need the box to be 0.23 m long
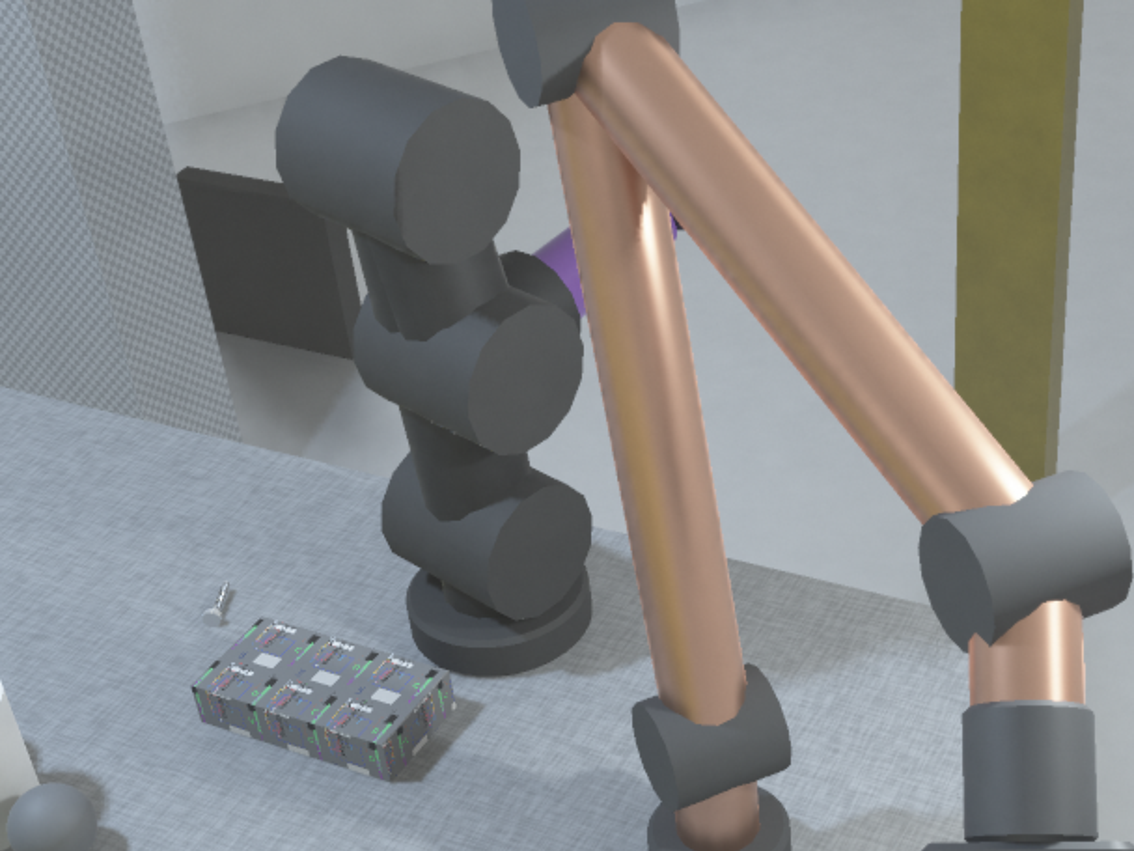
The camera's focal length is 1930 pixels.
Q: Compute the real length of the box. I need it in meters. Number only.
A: 0.17
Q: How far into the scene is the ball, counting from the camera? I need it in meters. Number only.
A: 1.25
